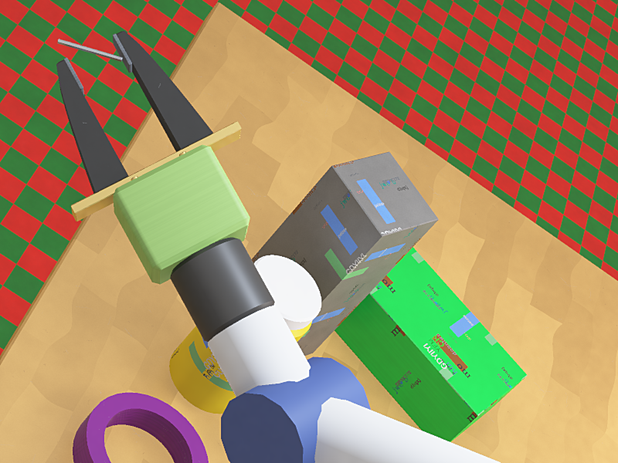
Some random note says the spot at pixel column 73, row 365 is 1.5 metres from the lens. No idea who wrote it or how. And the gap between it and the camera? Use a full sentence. The z-distance from the camera to the spot at pixel column 73, row 365 is 1.445 metres.
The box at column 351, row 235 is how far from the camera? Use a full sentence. The depth of the box at column 351, row 235 is 1.449 metres.
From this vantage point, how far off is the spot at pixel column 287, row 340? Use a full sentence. The spot at pixel column 287, row 340 has a depth from the camera of 1.128 metres.
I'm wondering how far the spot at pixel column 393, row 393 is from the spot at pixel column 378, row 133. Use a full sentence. A straight line from the spot at pixel column 378, row 133 to the spot at pixel column 393, row 393 would be 0.34 metres long.
